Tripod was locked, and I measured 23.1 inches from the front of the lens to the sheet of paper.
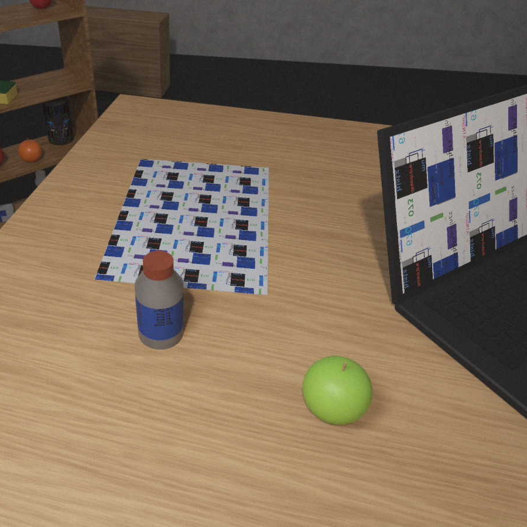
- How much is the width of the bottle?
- 1.5 inches
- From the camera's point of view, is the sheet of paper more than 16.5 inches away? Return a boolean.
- true
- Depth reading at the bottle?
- 16.3 inches
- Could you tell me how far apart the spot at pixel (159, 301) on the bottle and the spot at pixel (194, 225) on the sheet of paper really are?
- 7.5 inches
